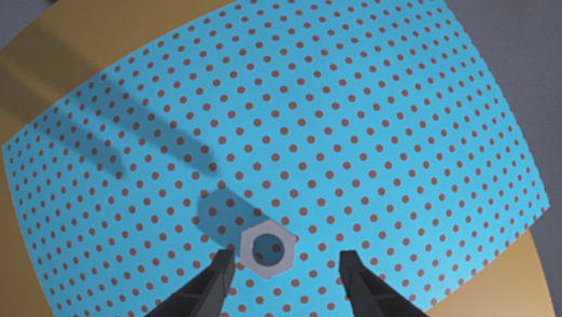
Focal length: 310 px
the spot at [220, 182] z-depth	20 centimetres.
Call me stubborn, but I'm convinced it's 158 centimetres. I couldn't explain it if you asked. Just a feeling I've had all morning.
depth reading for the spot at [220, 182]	20 centimetres.
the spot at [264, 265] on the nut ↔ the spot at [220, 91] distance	12 centimetres.
